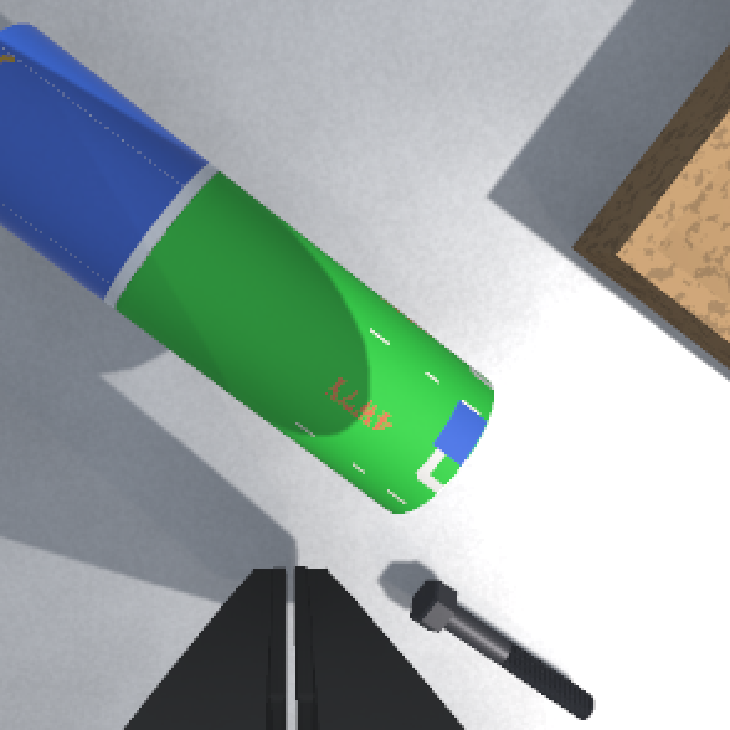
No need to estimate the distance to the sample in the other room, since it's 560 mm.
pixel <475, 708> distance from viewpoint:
119 mm
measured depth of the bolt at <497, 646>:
112 mm
